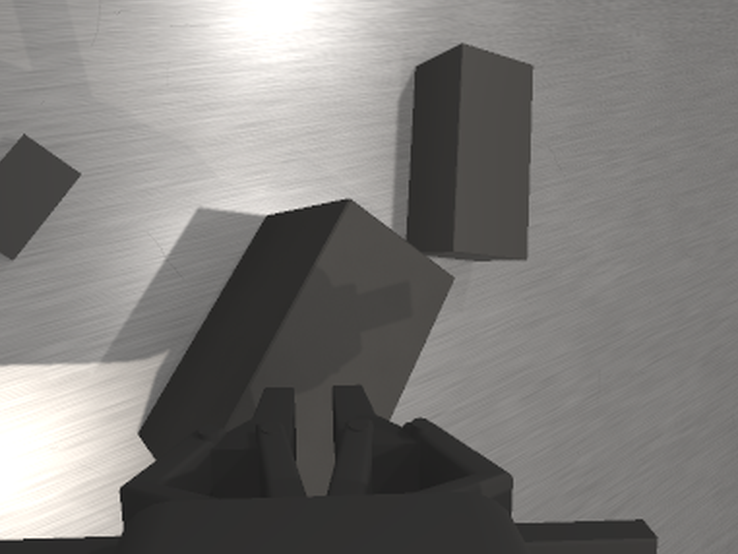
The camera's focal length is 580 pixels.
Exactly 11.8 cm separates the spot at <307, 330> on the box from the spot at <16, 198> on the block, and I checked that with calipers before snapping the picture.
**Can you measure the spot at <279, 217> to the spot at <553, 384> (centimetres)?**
Around 20.7 cm

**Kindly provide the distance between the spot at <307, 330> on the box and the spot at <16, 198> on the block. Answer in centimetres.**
11.8 cm

